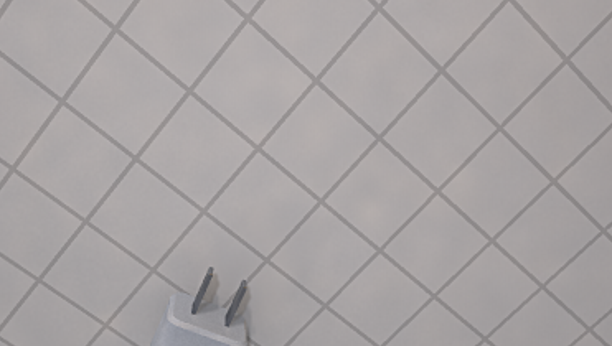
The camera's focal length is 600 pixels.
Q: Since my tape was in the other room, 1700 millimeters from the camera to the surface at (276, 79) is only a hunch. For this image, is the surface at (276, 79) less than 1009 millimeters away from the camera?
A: Yes.
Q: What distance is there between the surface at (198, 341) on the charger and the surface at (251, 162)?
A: Approx. 64 millimeters.
